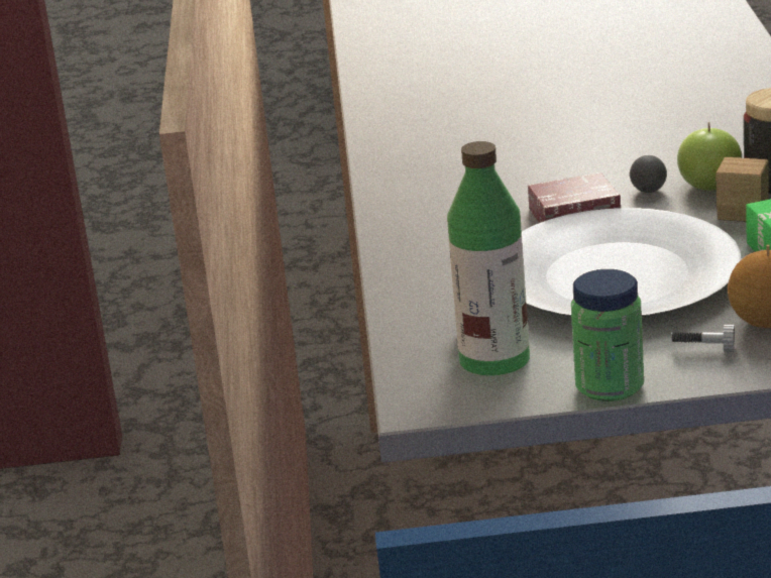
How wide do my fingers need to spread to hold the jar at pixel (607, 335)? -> Something like 0.2 feet.
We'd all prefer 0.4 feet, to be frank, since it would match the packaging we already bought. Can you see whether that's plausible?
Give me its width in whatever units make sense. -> 0.2 feet, roughly.
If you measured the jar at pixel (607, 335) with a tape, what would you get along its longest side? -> close to 0.4 feet
